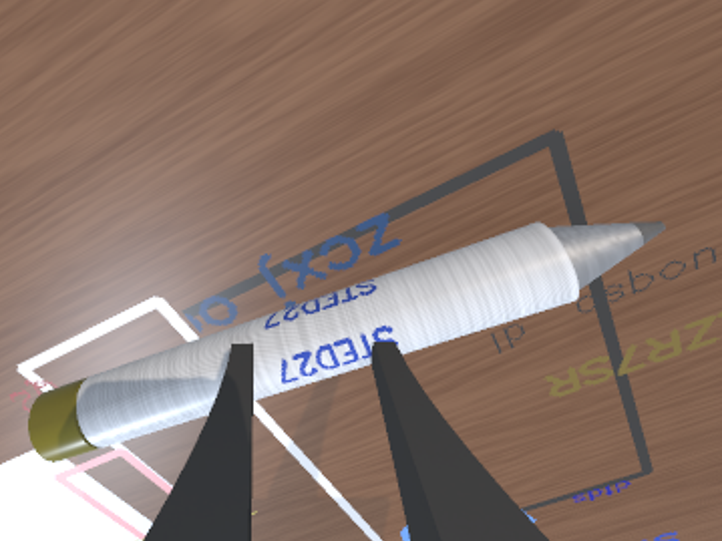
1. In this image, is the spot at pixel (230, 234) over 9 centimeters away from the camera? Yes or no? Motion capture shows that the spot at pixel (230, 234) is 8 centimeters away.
no
